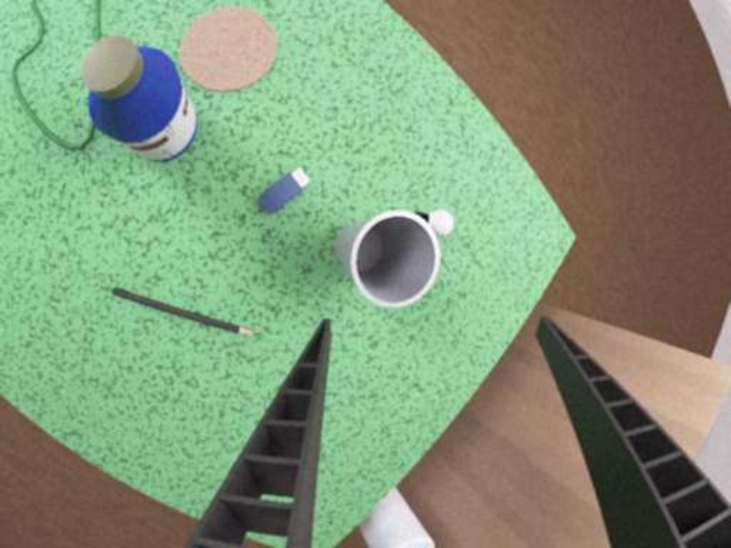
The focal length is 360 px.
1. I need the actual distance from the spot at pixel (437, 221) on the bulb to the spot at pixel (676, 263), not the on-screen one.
approximately 102.4 inches
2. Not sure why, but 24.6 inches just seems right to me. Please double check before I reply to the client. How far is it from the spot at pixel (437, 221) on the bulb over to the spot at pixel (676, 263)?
approximately 102.4 inches
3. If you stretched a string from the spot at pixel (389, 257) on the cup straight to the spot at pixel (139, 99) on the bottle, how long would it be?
approximately 9.3 inches
